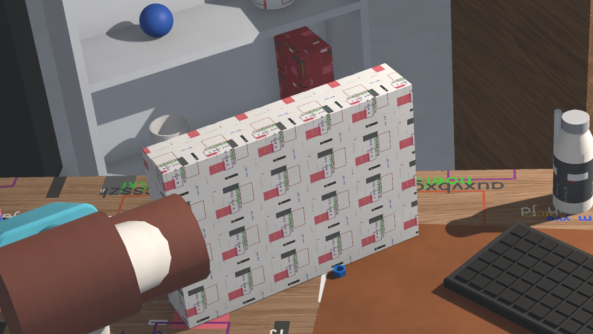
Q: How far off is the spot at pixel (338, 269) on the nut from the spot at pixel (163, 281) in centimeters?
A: Around 37.4 cm
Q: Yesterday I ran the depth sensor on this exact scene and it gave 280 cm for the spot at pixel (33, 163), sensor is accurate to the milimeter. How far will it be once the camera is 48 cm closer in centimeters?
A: 232 cm
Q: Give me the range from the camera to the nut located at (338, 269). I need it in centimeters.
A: Around 149.3 cm
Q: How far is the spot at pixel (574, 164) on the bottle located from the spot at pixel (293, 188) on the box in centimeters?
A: Around 32.8 cm
